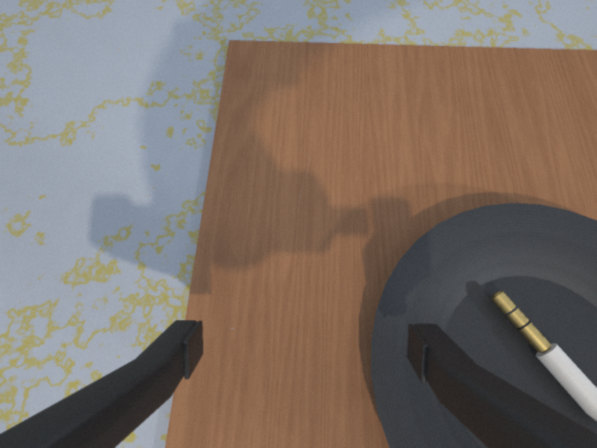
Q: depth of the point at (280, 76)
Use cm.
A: 22.9
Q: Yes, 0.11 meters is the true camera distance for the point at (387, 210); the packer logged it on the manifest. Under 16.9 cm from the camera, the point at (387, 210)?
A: yep
